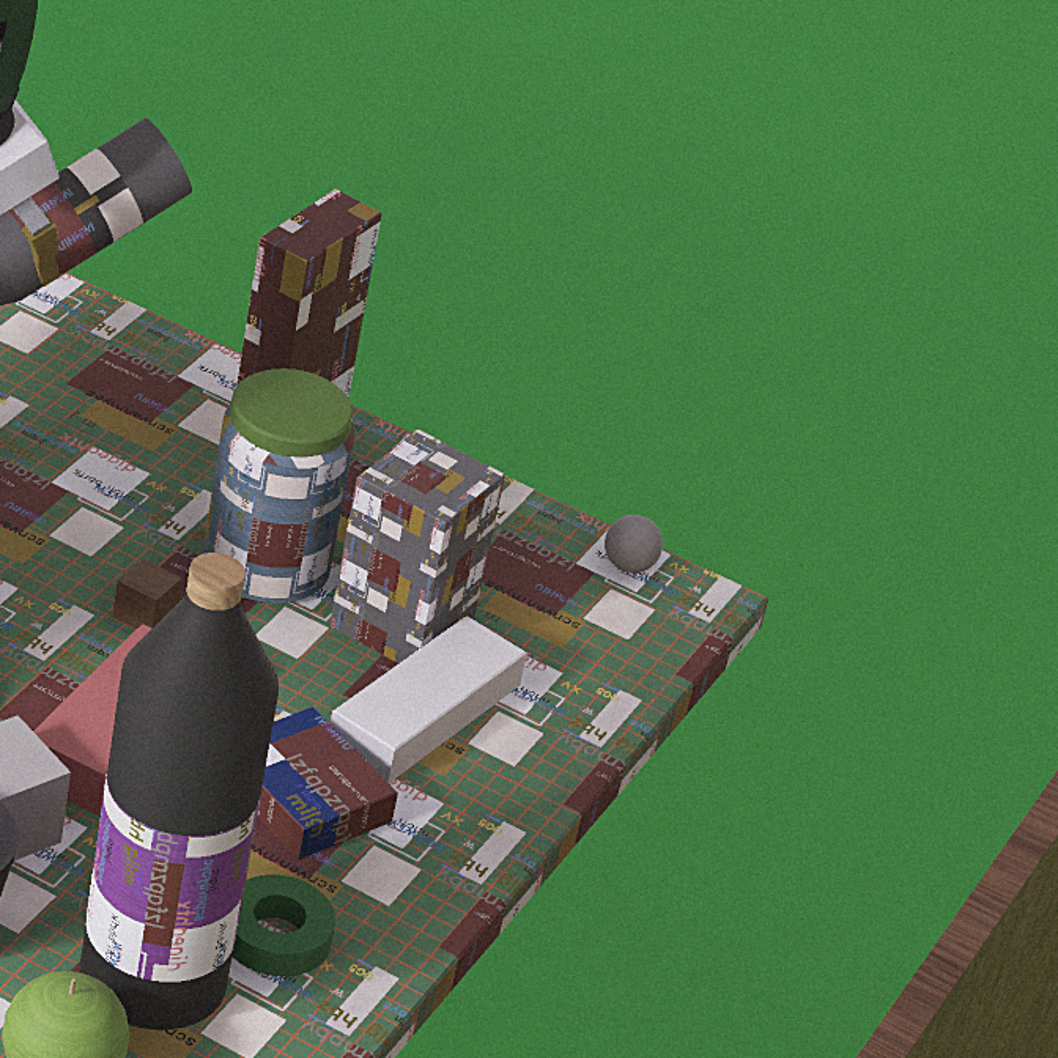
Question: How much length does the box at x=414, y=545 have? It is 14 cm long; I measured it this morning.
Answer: 14 cm

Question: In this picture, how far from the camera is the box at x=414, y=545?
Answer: approx. 228 cm

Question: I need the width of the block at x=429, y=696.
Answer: approx. 5 cm

